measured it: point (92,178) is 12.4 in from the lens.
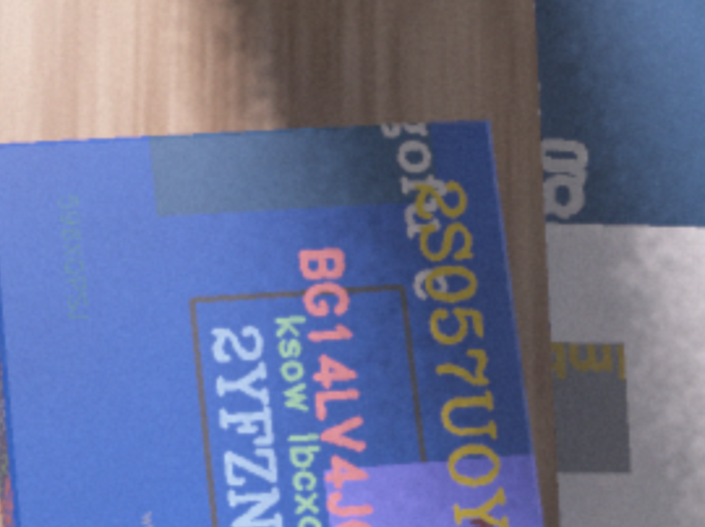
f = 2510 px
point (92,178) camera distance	12.4 in
